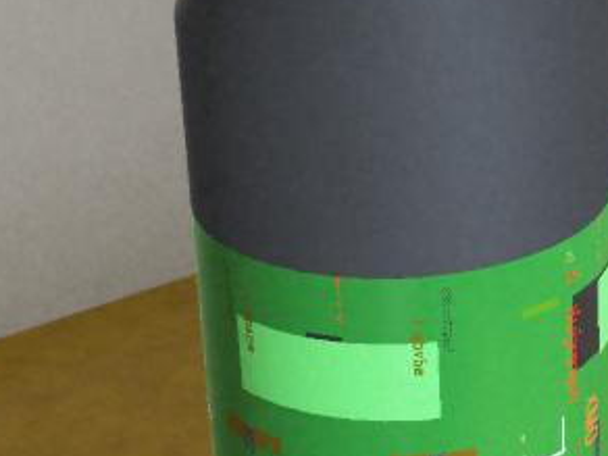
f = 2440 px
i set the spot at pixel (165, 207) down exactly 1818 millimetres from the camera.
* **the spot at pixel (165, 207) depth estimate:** 1818 millimetres
